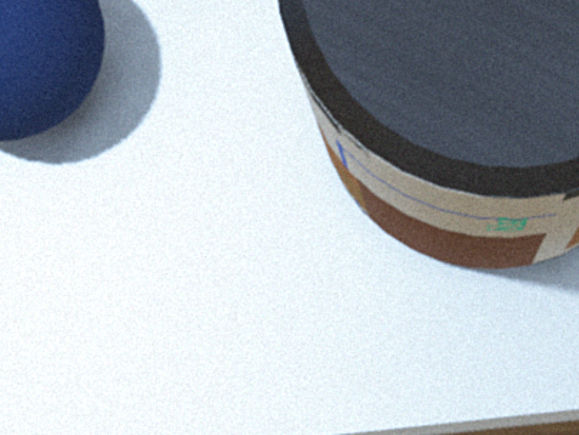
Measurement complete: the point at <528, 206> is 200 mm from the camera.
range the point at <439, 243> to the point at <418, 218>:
19 mm.
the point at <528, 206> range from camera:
200 mm.
